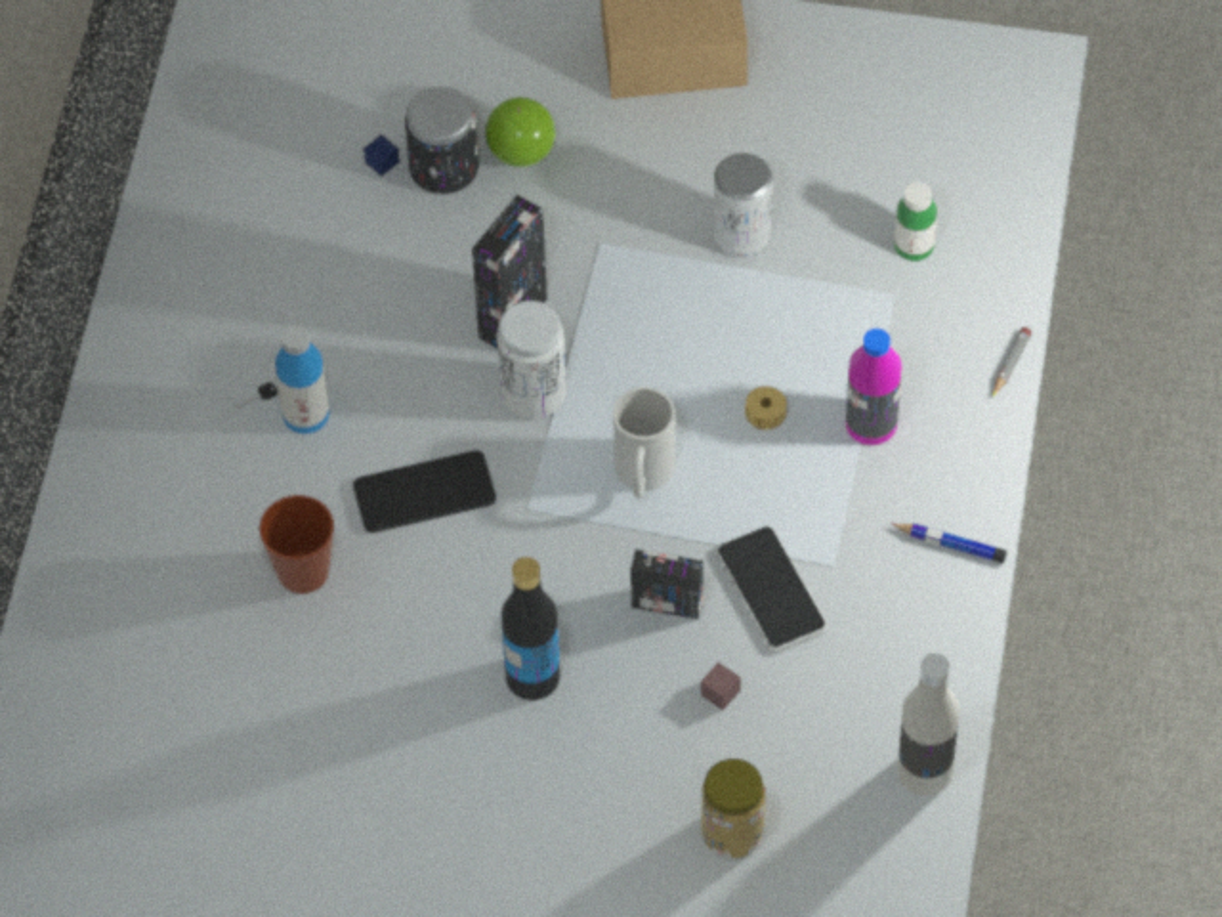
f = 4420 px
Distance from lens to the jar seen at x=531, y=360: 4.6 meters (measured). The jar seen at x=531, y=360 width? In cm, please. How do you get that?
Depth ≈ 460.0 cm (from the question)
Endpoints: (499, 362), (563, 357)
Apparent size = sqrt((563 - 499)^2 + (362 - 357)^2) = 64 px
Real size = depth * apparent size / focal length = 460.0 * 64 / 4420 = 6.7 cm
